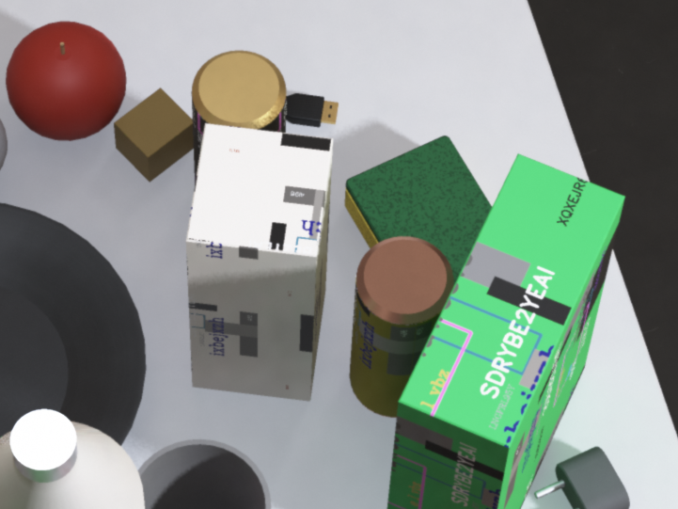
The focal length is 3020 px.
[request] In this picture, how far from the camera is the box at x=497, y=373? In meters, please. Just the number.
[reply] 1.52
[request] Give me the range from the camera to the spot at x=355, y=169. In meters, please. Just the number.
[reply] 1.82
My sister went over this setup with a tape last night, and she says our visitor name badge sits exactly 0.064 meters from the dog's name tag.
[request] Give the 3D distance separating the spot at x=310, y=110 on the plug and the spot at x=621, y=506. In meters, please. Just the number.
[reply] 0.31
